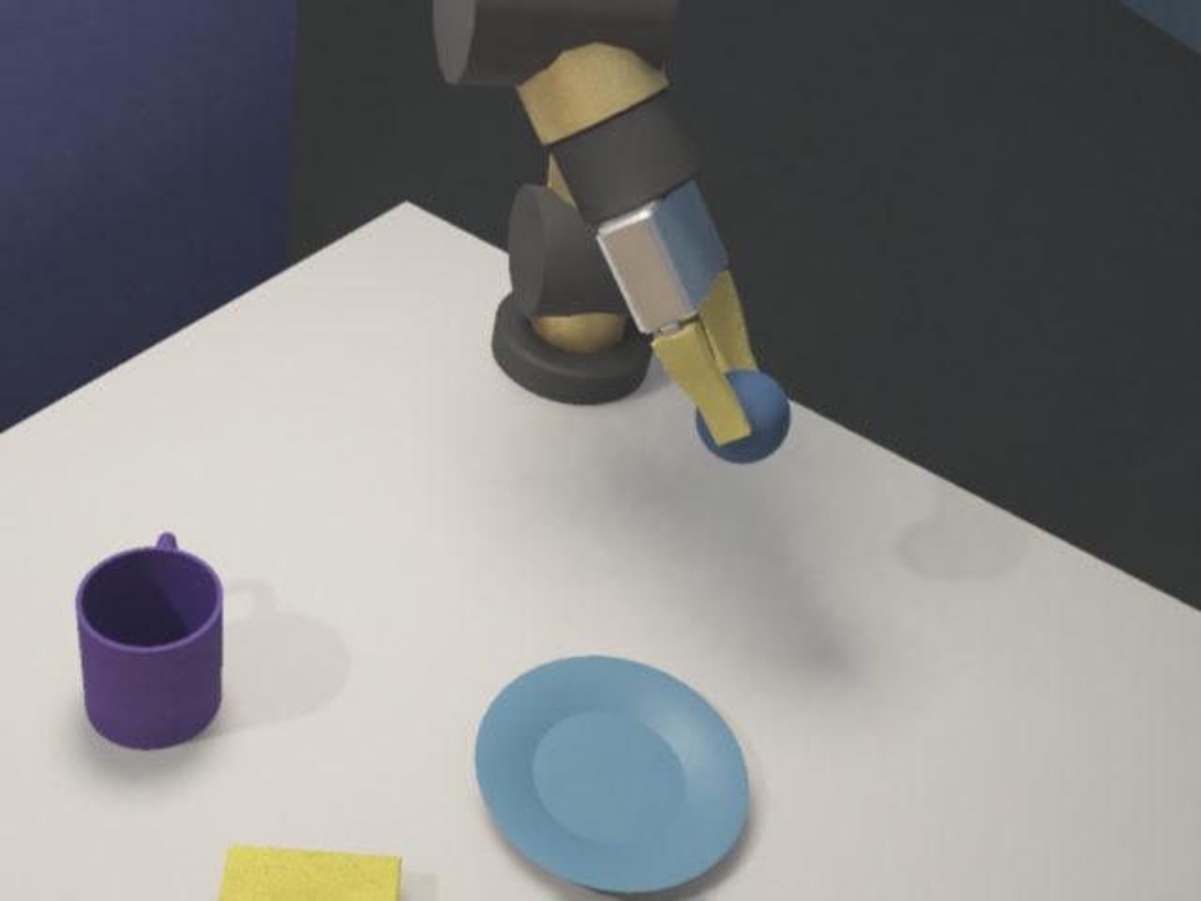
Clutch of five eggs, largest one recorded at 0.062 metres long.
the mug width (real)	0.073 metres
